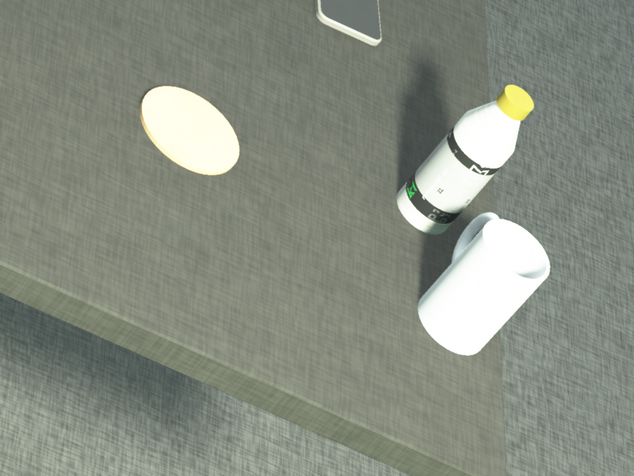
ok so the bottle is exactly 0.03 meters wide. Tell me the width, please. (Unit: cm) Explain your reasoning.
Real size: about 3.0 cm (as stated)
No estimate is needed, so the answer is 3.0 cm.
